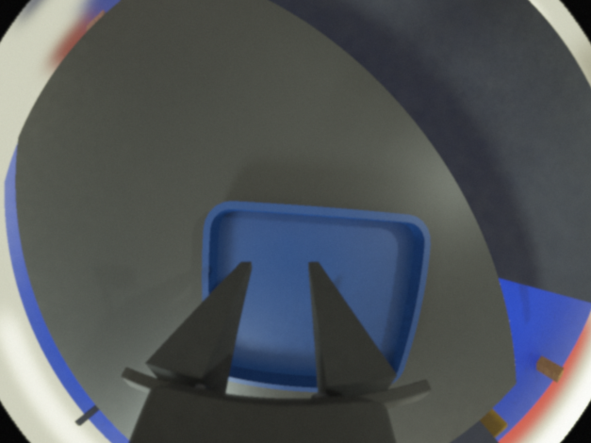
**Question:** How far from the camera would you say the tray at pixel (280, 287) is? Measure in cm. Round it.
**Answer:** 21cm.

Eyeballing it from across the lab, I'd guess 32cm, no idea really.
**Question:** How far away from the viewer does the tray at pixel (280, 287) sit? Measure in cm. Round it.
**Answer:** 21cm.

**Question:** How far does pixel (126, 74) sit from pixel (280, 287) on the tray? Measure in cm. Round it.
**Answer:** 43cm.

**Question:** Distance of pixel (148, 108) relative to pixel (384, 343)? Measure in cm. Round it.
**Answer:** 43cm.

